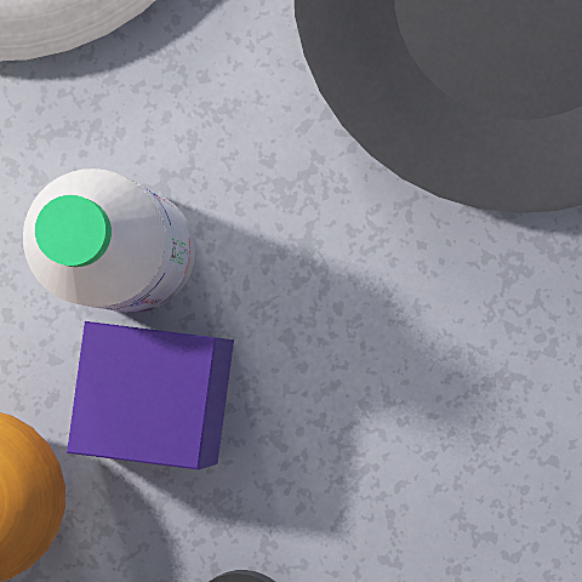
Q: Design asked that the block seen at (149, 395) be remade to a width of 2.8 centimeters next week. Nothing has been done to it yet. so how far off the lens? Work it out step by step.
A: Real size ≈ 7.3 cm
Endpoints: (75, 386), (224, 406)
Size in the image = √((224 − 75)² + (406 − 386)²) = 150 px
Focal length ≈ 2010 px
Distance = focal length × real size ÷ size in the image = 2010 × 7.3 ÷ 150 = 97.8 cm
